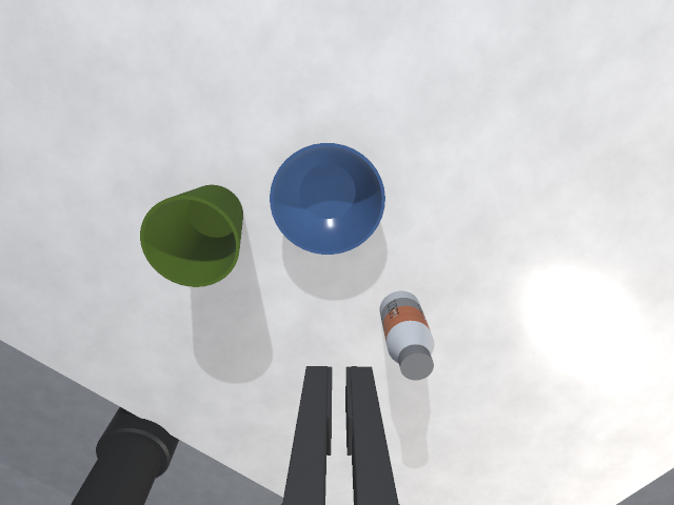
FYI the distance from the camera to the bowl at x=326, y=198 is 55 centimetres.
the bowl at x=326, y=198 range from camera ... 55 centimetres
